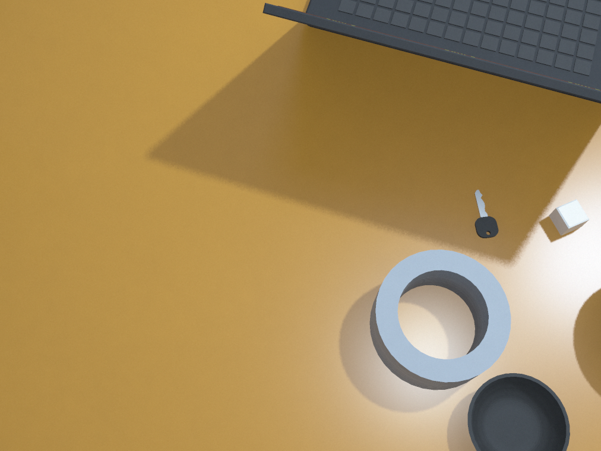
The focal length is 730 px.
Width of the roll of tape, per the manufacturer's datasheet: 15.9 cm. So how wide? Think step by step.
Physical size: about 15.9 cm, as given
Answer: 15.9 cm
